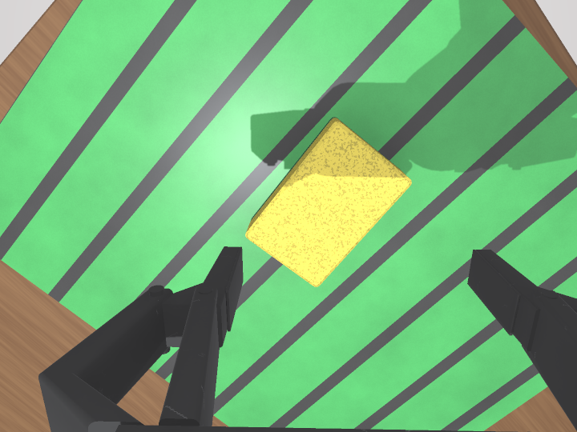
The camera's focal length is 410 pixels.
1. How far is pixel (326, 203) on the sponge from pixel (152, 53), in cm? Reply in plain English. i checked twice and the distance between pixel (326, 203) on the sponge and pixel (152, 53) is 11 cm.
In the real scene, pixel (326, 203) on the sponge and pixel (152, 53) are separated by 11 cm, point to point.
